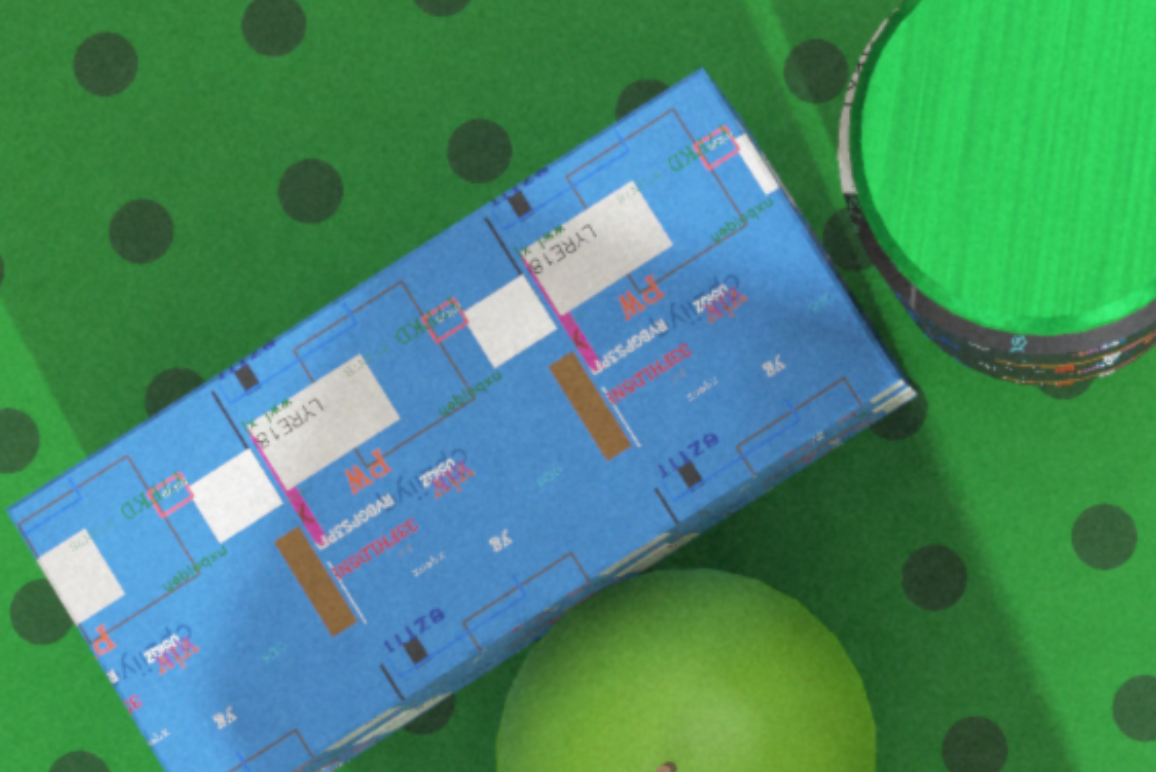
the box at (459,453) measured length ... 134mm
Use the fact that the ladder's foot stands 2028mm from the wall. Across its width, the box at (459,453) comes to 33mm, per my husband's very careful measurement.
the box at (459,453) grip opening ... 33mm
